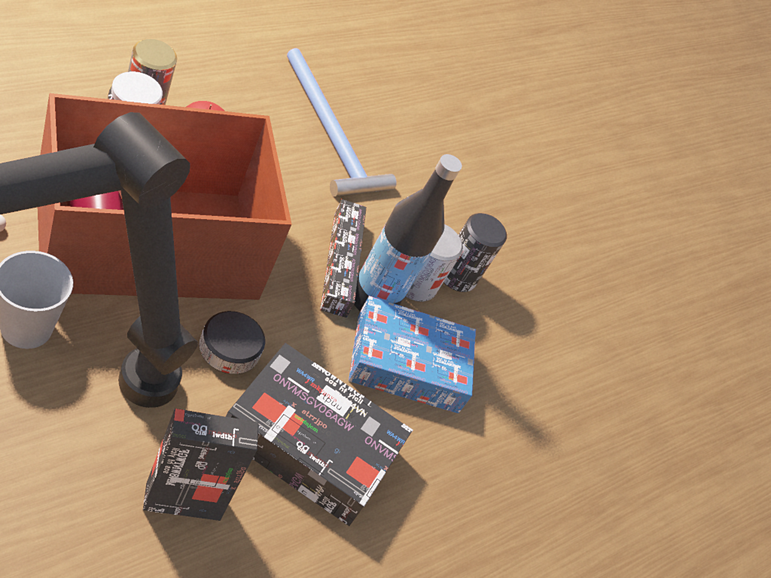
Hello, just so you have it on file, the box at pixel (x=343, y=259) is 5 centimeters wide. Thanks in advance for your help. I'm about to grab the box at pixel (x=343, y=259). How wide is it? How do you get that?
Real size = 5.0 cm (your figure)
So the width is 5.0 cm.
